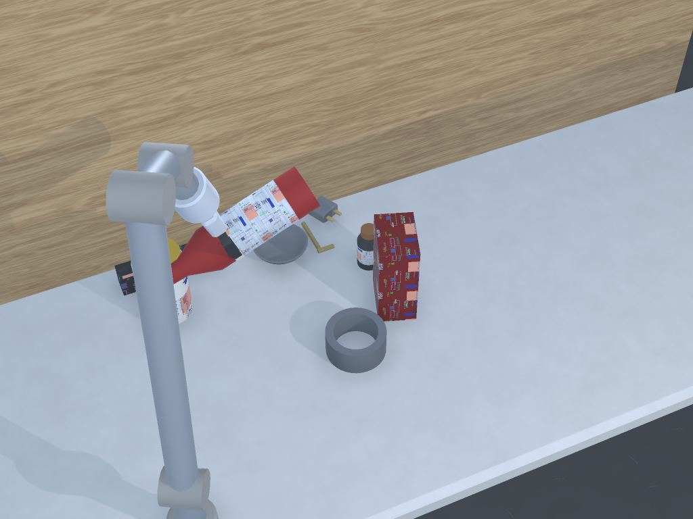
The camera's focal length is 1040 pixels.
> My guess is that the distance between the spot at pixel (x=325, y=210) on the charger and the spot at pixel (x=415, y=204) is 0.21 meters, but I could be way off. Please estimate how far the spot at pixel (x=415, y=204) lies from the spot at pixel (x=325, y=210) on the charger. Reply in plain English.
Going straight from the spot at pixel (x=325, y=210) on the charger to the spot at pixel (x=415, y=204) covers 0.18 meters.
